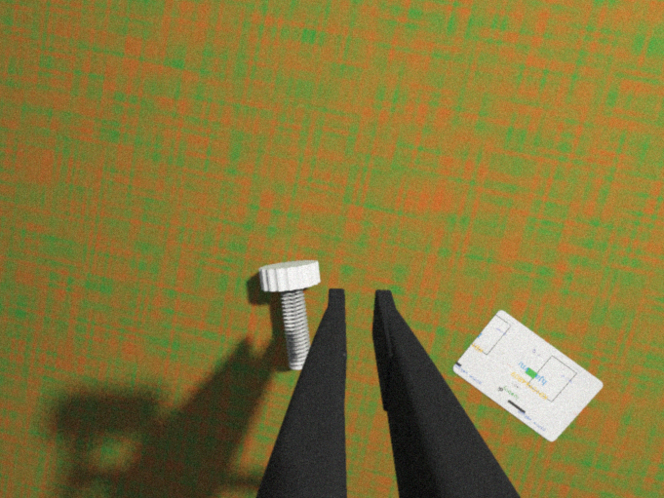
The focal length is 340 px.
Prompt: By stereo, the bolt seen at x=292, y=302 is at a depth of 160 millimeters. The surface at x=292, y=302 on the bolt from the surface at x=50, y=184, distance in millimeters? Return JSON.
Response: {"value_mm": 151}

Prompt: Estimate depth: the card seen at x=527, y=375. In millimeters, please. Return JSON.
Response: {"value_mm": 170}

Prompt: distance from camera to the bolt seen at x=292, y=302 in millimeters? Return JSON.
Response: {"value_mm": 160}

